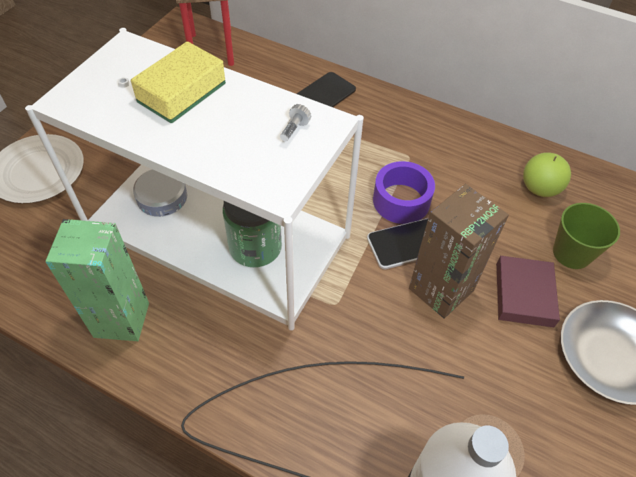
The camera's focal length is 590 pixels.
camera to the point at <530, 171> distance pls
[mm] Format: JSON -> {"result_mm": 1024}
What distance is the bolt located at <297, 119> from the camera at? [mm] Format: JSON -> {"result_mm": 748}
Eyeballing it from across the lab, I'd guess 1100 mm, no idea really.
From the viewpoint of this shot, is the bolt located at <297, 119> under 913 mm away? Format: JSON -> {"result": true}
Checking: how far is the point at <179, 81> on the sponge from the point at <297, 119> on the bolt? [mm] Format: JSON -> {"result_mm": 159}
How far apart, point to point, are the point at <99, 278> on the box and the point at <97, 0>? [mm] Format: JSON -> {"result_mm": 2072}
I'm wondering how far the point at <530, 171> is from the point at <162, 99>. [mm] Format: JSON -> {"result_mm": 631}
